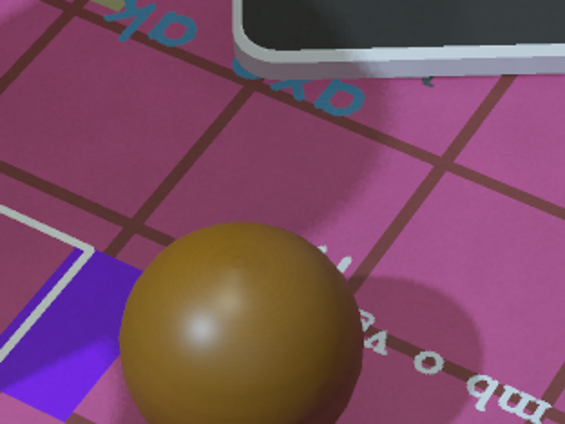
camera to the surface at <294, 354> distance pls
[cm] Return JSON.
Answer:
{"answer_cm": 41.8}
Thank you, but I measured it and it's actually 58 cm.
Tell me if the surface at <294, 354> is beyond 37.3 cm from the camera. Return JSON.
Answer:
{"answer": true}
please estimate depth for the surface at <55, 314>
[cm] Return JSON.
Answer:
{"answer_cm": 65.3}
